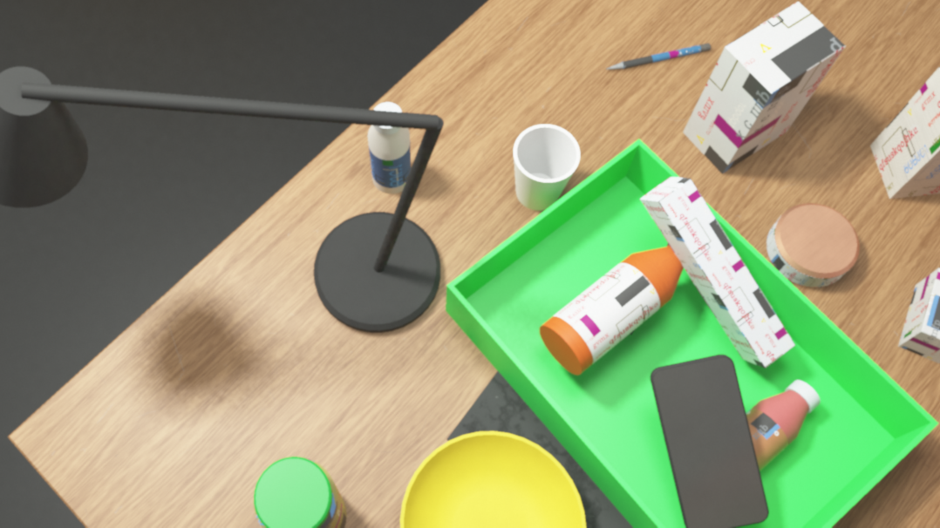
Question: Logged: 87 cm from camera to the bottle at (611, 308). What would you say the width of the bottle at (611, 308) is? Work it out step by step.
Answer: Distance from the camera ≈ 87.0 cm (from the question)
Edge pixels: (595, 282), (633, 328)
Size in the image = √((633 − 595)² + (328 − 282)²) = 60 px
Focal length ≈ 940 px
True size = distance from the camera × size in the image / focal length = 87.0 × 60 / 940 = 5.6 cm
